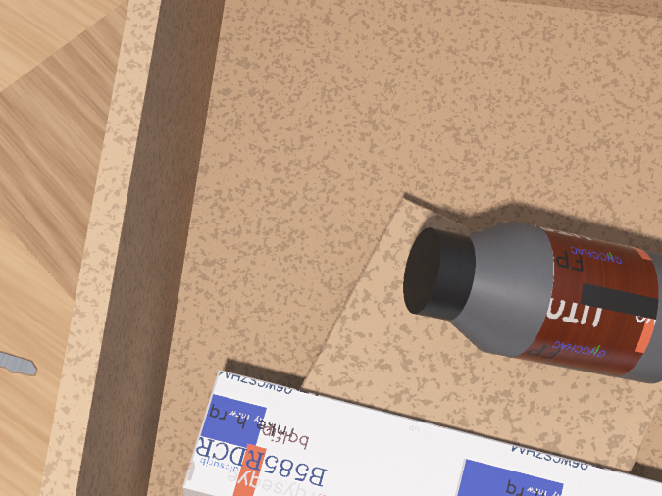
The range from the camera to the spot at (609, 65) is 75.5 cm.
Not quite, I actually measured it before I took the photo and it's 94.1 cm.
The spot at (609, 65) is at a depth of 94.1 cm.
